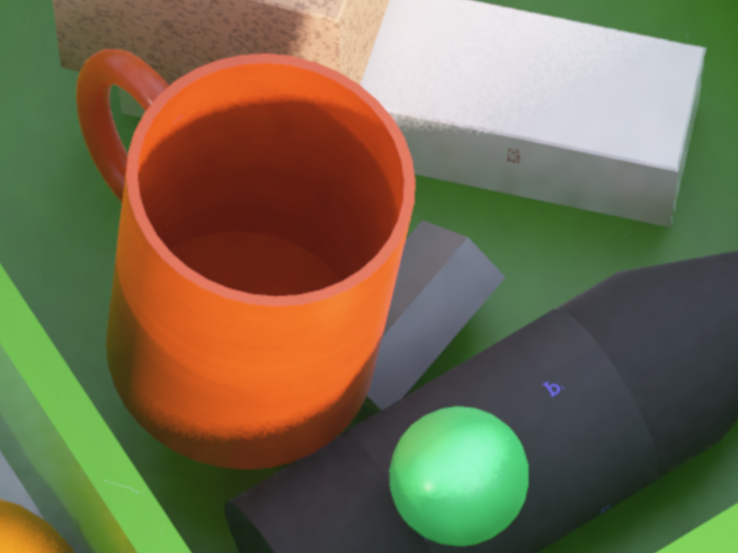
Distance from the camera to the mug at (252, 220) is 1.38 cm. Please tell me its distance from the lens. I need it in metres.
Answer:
About 1.38 metres, going by the photo. Is 1.38 cm a typo?
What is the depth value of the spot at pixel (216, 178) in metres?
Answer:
about 1.35 metres
